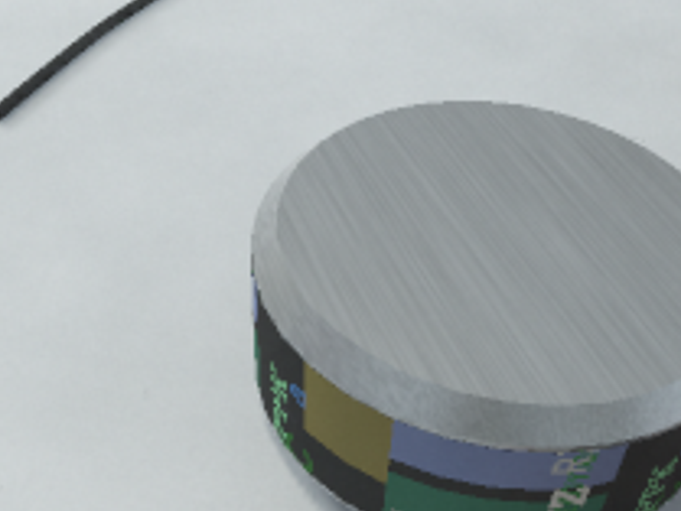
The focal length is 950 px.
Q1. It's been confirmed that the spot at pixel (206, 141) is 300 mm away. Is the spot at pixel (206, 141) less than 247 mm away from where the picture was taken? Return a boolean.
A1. false

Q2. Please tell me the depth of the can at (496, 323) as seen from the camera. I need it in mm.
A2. The camera is 175 mm from the can at (496, 323).

